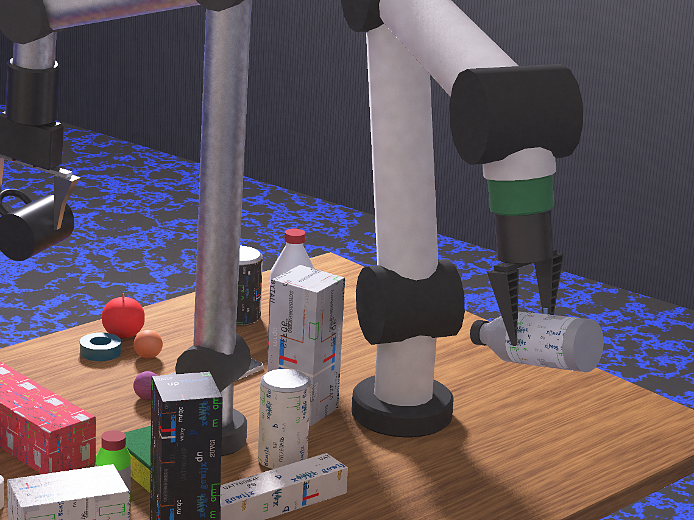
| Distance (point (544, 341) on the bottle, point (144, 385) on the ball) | 0.7 m |
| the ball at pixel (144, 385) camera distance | 2.4 m |
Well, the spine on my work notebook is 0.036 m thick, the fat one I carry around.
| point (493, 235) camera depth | 5.3 m |
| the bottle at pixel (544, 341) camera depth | 2 m |
